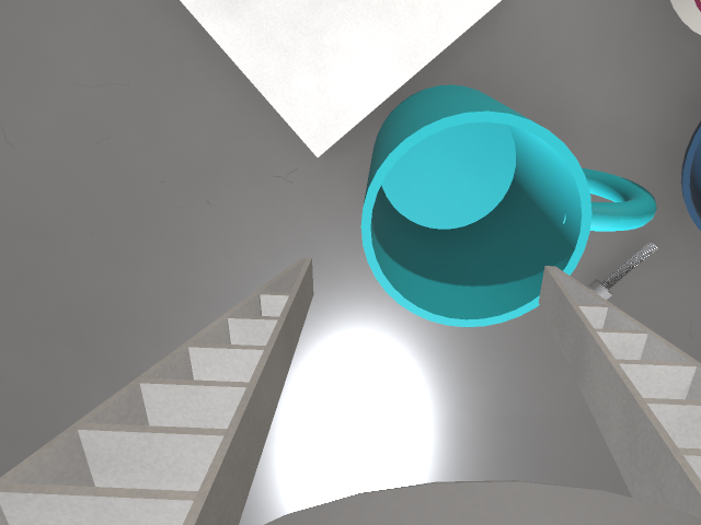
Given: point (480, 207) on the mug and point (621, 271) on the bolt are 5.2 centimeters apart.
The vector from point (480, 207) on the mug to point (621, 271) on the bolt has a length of 5.2 centimeters.
